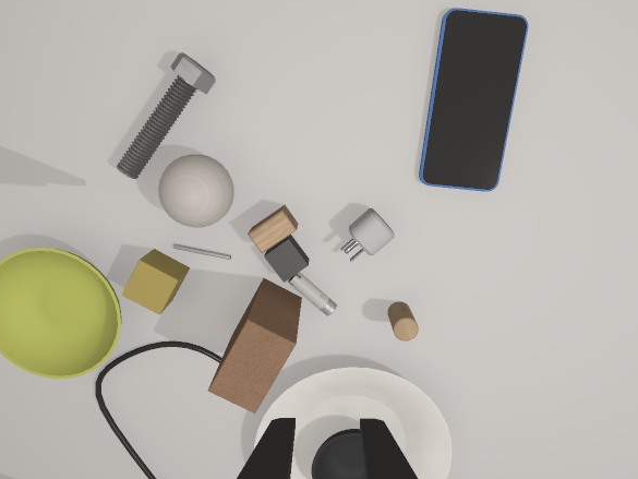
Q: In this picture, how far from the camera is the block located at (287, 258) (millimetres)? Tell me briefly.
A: Estimated at 411 mm.
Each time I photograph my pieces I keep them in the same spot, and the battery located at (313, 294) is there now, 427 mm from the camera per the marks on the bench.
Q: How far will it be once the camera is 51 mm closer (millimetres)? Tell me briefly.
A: That comes to 376 mm.
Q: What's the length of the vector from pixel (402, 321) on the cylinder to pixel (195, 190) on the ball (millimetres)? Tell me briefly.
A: 206 mm
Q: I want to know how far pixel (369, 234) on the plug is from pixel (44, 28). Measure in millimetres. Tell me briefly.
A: 323 mm
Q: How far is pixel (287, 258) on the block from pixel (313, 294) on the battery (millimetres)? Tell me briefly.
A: It comes to 44 mm.
